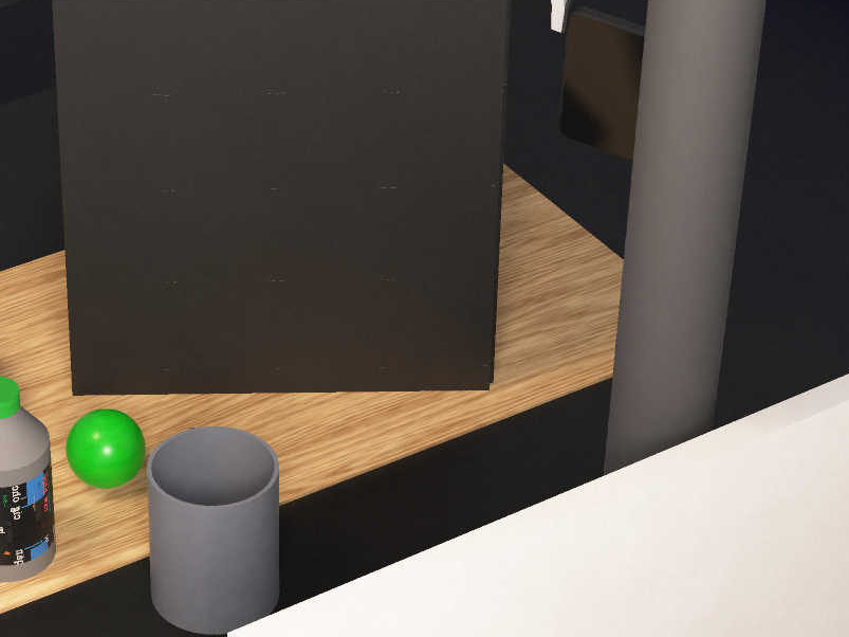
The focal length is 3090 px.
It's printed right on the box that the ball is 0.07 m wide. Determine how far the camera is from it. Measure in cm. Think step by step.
Real size ≈ 7.0 cm (given)
Opposite edges: (66, 448), (145, 448)
Apparent size = 145 − 66 = 79 px
Depth = focal length × real size / apparent size = 3090 × 7.0 / 79 = 273.8 cm
